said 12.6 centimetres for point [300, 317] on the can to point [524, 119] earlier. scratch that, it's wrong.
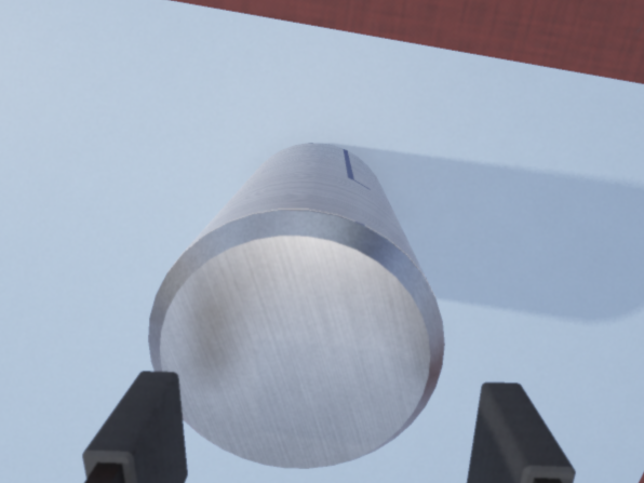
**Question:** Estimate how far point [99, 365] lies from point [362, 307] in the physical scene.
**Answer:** Estimated: 20.3 centimetres.

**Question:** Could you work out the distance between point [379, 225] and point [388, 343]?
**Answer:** roughly 2.5 centimetres

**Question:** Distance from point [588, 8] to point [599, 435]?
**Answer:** Roughly 21.8 centimetres.

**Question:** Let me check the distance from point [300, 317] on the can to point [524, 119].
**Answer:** About 15.5 centimetres, straight-line.

